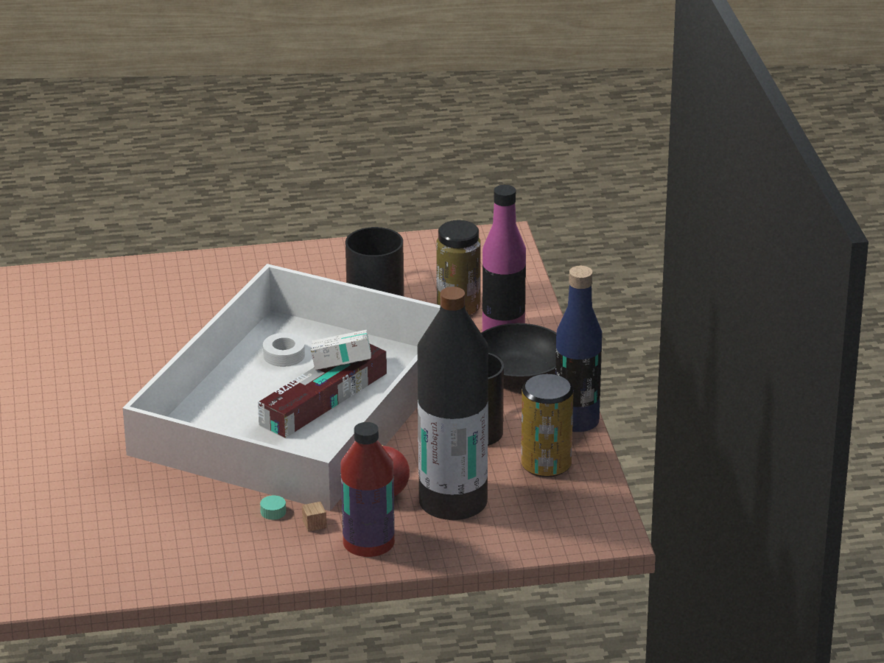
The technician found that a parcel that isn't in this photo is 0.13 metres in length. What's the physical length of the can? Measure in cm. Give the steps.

Distance ≈ 351.2 cm
Edge pixels: (545, 477), (548, 374)
Size in pixels = sqrt((548 - 545)^2 + (477 - 374)^2) = 103 px
Focal length ≈ 2720 px
Real size = distance * size in pixels / focal length = 351.2 * 103 / 2720 = 13.3 cm
